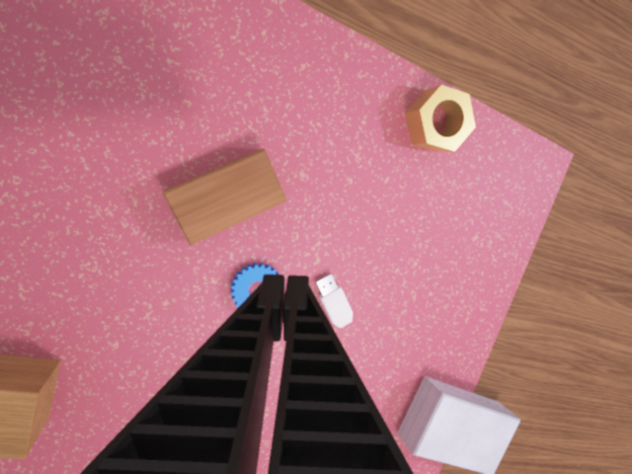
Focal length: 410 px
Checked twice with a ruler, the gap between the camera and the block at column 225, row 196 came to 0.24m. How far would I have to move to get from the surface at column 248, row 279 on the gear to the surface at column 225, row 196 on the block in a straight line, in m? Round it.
0.06m.
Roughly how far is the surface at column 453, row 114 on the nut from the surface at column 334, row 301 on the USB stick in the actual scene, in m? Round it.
0.16m.
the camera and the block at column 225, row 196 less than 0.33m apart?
Yes.
